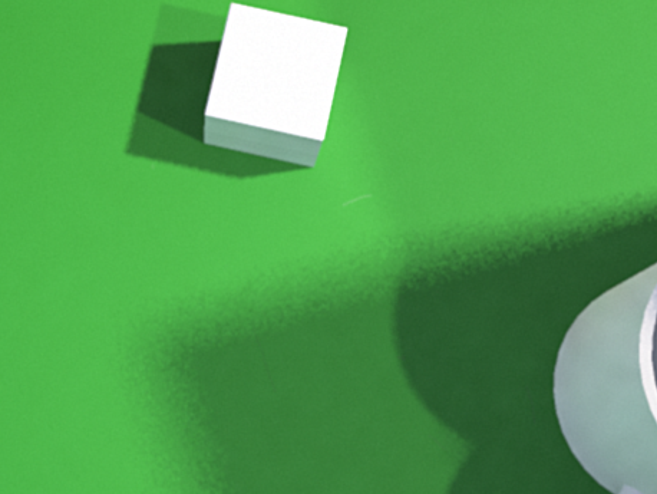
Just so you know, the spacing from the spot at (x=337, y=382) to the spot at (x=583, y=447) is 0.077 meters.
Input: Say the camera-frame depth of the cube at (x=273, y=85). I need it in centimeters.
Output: 45.3
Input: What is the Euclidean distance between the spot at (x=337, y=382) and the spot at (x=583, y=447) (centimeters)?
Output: 7.7
